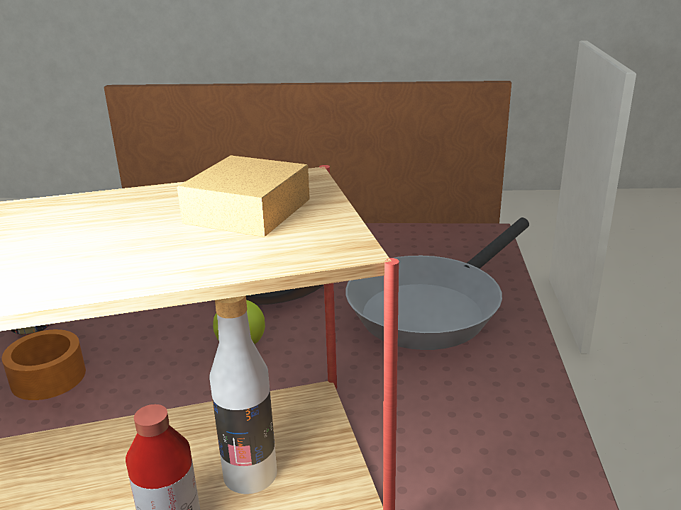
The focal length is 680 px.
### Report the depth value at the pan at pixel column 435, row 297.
111.7 cm

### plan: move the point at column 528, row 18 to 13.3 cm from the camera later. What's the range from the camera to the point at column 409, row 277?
115.8 cm

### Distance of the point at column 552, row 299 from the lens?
288.7 cm

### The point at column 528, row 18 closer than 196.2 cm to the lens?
No

